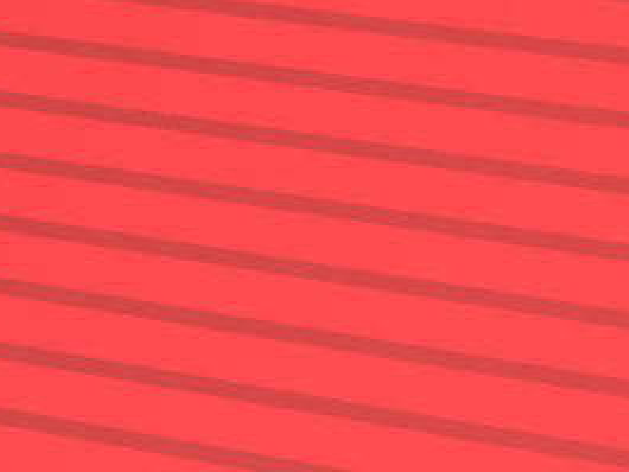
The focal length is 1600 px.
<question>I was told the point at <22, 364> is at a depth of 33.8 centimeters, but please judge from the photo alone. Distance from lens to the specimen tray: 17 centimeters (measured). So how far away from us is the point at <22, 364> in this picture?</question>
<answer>approximately 27 centimeters</answer>
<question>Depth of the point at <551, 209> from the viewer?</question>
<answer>approximately 24.9 centimeters</answer>
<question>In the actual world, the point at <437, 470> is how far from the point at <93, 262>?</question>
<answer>approximately 6.8 centimeters</answer>
